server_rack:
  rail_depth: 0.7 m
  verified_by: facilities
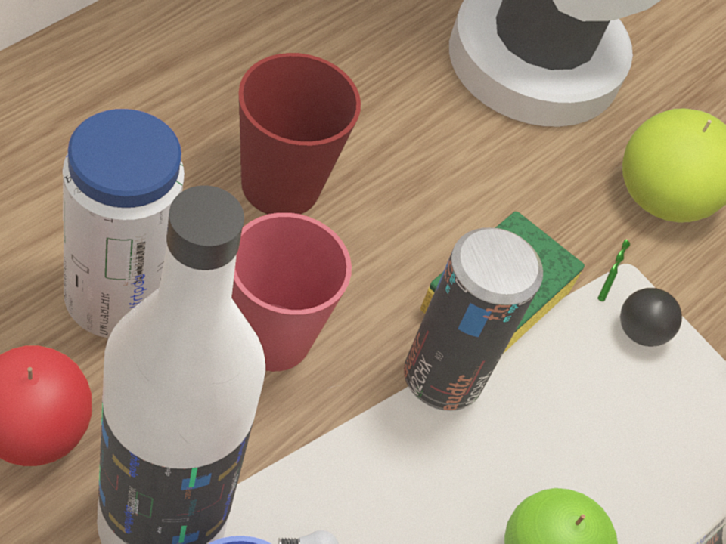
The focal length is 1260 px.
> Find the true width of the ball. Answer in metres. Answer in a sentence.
I'd say 0.039 m.
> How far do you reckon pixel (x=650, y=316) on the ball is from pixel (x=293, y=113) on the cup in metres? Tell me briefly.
approx 0.277 m
